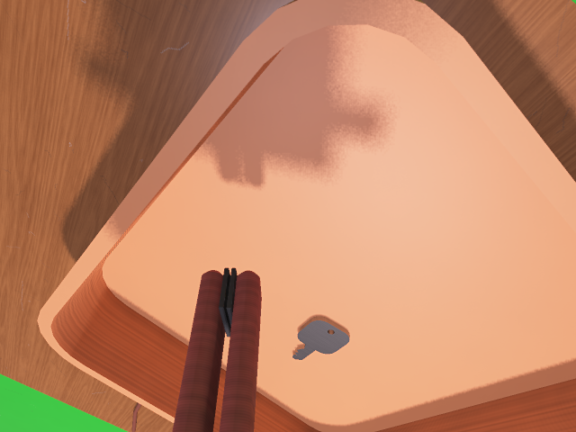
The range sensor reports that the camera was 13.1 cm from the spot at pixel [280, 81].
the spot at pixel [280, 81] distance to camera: 13.1 cm
